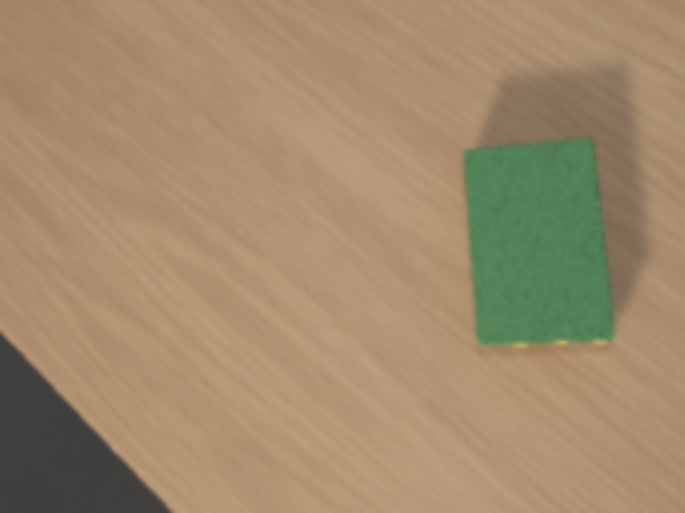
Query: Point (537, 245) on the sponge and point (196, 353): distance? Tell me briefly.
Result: 0.187 metres
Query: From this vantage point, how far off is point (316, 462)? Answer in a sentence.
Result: Point (316, 462) sits about 0.436 metres away.
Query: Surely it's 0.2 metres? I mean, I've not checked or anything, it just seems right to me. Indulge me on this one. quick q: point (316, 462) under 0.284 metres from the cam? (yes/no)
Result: no
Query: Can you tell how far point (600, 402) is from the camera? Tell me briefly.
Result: Looks like 0.407 metres.
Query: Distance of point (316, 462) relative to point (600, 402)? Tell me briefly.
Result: Approximately 0.139 metres.
